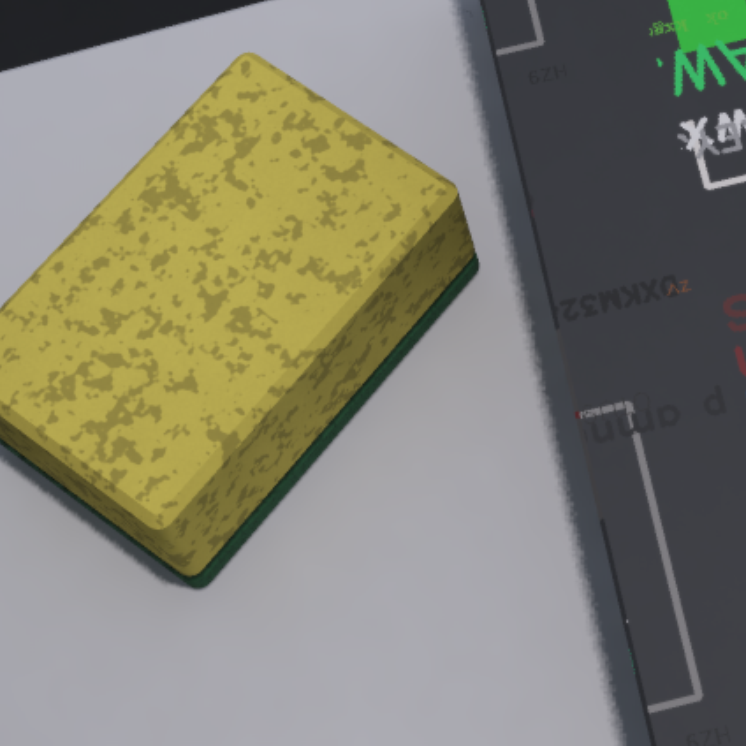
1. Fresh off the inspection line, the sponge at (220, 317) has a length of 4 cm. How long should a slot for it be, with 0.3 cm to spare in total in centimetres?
4.3 cm
